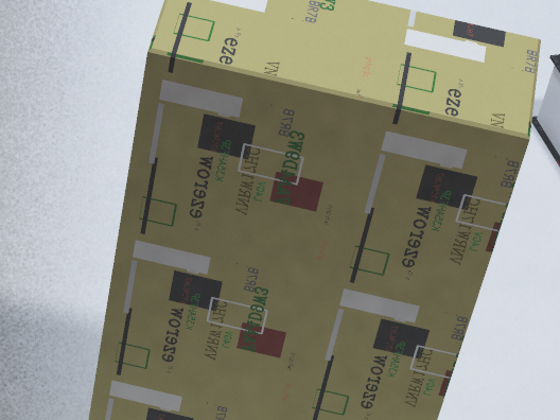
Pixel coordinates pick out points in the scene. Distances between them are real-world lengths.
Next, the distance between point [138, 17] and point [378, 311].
about 26.5cm
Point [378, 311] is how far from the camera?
about 58cm
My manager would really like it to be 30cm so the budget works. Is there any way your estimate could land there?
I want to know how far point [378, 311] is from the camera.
about 58cm
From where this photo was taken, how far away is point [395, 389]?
about 59.9cm
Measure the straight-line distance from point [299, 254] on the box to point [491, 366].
about 16.3cm
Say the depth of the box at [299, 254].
about 57cm
